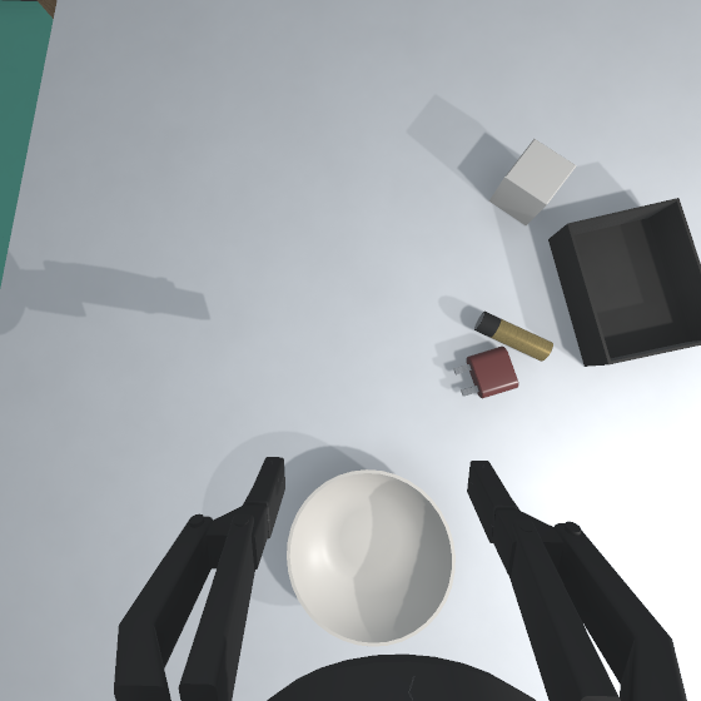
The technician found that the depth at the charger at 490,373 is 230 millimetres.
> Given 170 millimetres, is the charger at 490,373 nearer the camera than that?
no
